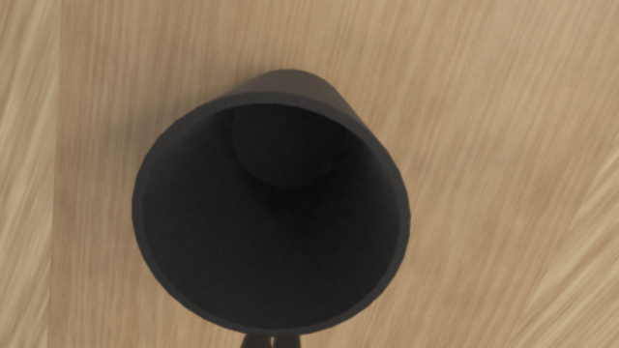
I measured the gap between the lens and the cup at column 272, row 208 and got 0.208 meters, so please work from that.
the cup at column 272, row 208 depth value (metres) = 0.208
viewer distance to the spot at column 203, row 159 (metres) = 0.184
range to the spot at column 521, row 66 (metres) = 0.203
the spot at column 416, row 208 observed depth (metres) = 0.229
